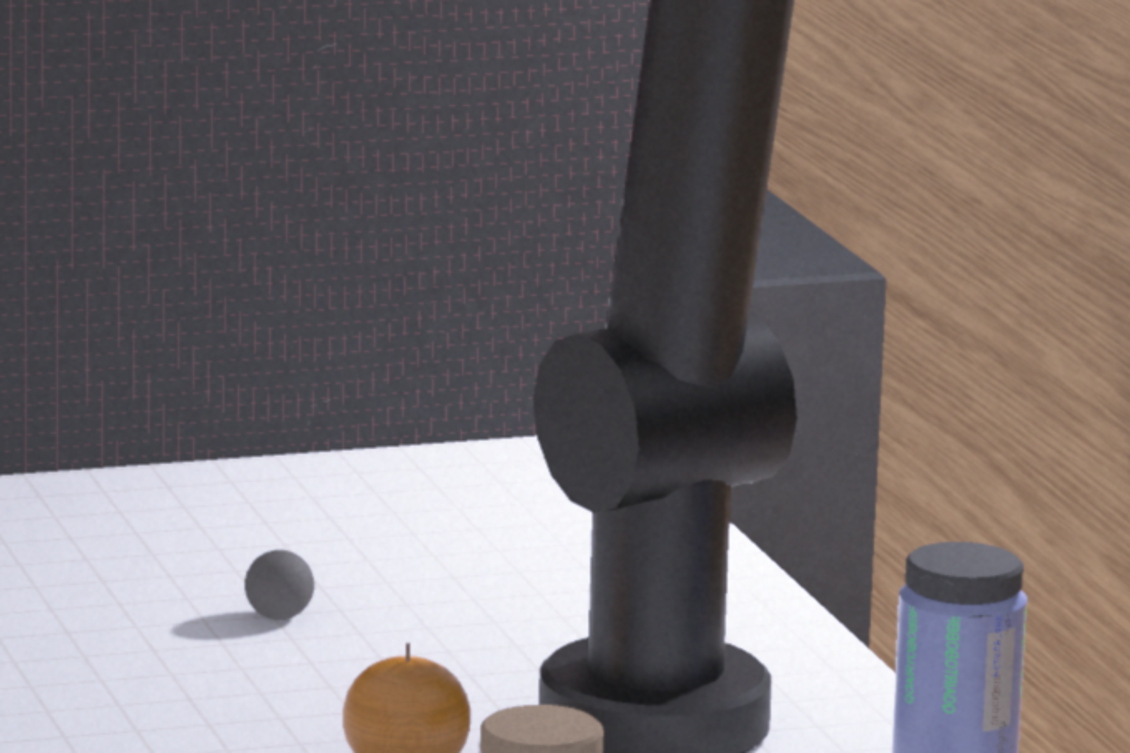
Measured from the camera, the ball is 3.15 meters away.
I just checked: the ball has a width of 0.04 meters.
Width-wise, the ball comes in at 0.04 meters.
